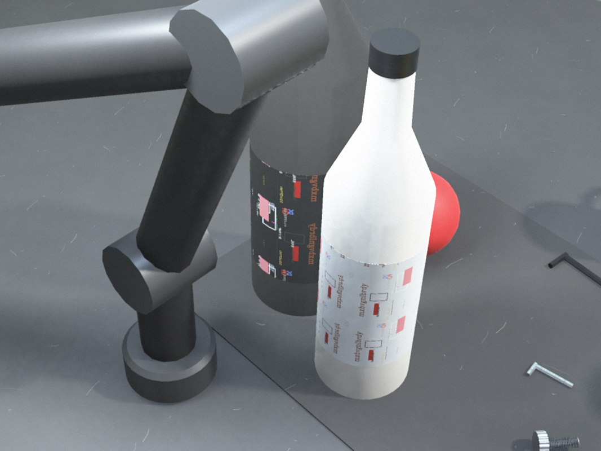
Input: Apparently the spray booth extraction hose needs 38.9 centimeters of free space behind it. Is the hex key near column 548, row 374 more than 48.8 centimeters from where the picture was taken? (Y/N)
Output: Y
